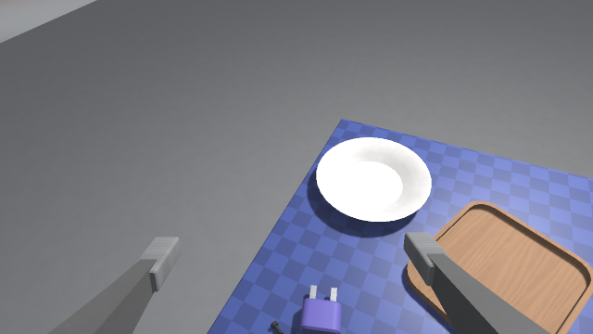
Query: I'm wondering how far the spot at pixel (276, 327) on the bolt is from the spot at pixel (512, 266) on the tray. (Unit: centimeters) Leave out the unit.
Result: 26.9
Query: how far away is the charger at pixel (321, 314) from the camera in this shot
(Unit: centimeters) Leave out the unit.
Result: 31.7
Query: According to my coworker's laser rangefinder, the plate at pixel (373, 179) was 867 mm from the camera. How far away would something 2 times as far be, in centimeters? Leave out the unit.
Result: 173.4
